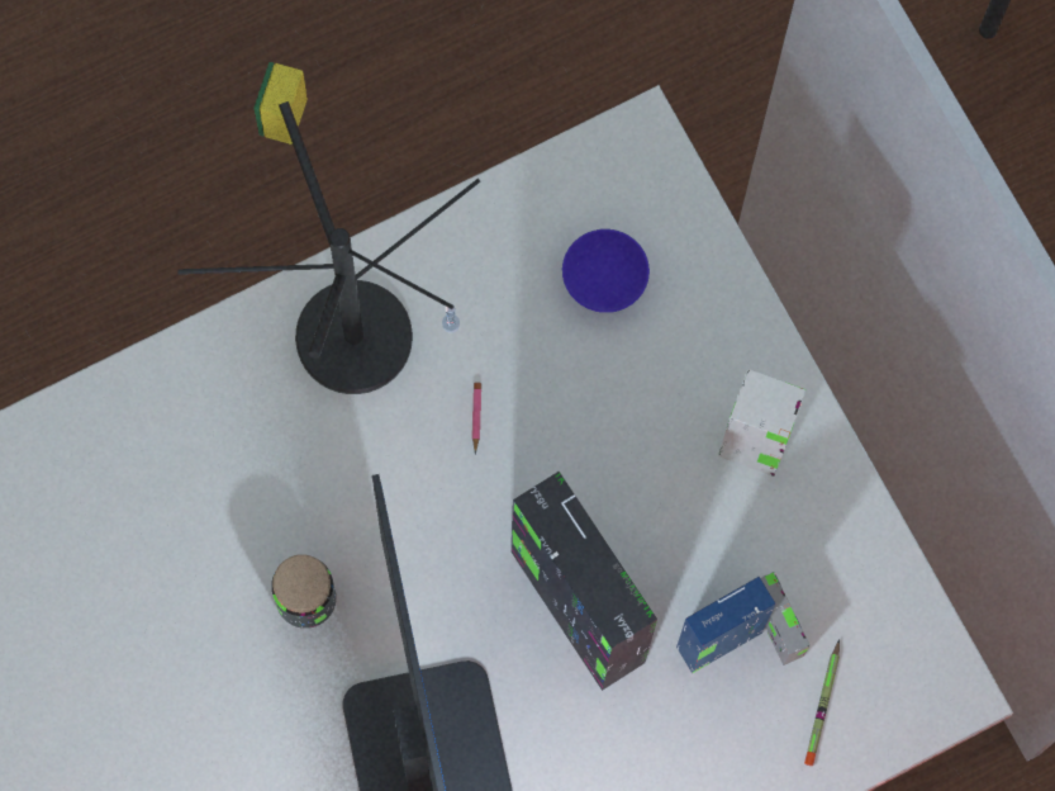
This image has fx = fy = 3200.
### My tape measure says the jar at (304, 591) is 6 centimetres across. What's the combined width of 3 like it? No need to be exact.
18 centimetres

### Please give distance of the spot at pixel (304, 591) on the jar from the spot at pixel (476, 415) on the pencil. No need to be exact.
27 centimetres

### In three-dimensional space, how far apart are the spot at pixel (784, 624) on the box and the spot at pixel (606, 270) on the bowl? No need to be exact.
42 centimetres

